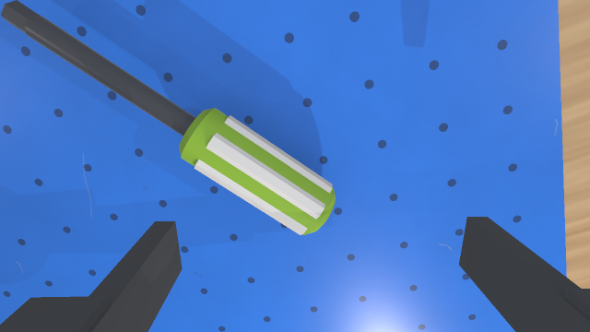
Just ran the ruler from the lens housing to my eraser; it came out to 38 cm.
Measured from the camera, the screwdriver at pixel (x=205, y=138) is 12 cm away.
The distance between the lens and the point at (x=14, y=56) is 14 cm.
